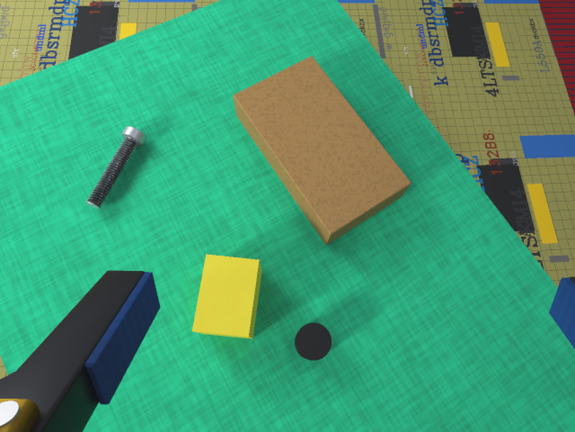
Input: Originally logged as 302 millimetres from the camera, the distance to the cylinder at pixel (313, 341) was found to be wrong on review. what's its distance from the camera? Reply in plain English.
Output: The camera is 288 millimetres from the cylinder at pixel (313, 341).
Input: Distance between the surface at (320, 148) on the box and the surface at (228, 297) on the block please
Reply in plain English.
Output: They're about 137 millimetres apart.
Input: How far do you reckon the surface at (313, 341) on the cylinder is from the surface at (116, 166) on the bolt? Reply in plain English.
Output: I'd say 213 millimetres.
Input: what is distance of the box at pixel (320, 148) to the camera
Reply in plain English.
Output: I'd estimate 327 millimetres.
